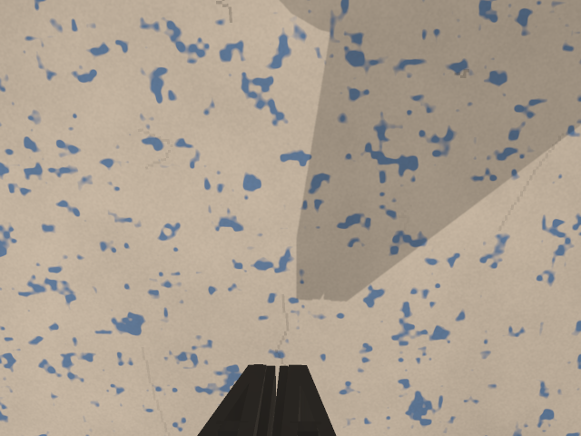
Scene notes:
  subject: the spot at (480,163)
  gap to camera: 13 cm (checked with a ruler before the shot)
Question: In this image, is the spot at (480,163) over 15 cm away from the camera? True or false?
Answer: False.

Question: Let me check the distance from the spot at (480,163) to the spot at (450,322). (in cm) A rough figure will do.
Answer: Straight line: 4 cm.

